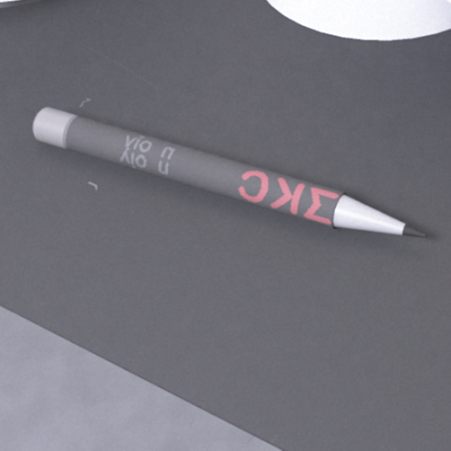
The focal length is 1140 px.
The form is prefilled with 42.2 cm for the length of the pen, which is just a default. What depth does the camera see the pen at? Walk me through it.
Actual size ≈ 11.0 cm
Endpoints: (34, 121), (426, 236)
Apparent size = sqrt((426 - 34)^2 + (236 - 121)^2) = 409 px
Distance from the camera = focal length * actual size / apparent size = 1140 * 11.0 / 409 = 30.7 cm
